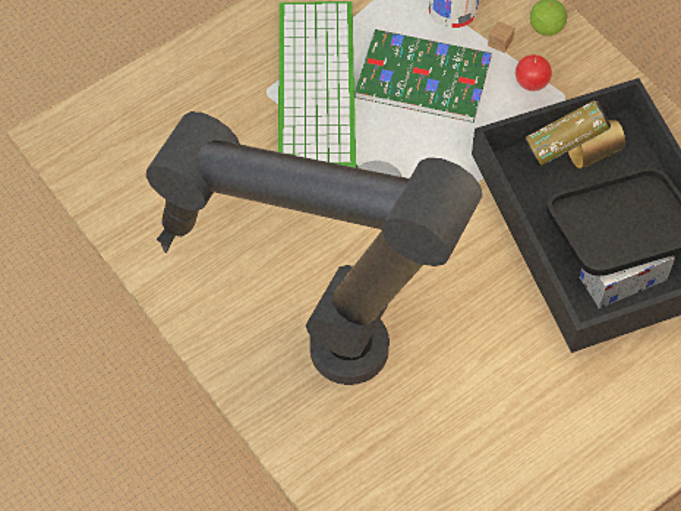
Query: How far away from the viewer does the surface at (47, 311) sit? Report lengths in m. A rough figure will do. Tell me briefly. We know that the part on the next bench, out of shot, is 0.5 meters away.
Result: 3.1 meters or so.
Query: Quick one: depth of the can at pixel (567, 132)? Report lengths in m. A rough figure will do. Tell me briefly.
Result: 2.4 meters, roughly.
